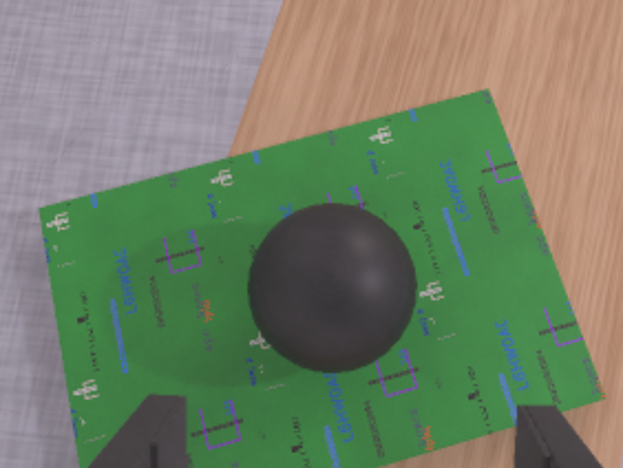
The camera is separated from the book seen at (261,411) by 292 millimeters.
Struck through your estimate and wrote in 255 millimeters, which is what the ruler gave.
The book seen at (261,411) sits 255 millimeters from the camera.
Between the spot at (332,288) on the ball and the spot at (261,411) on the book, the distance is 74 millimeters.
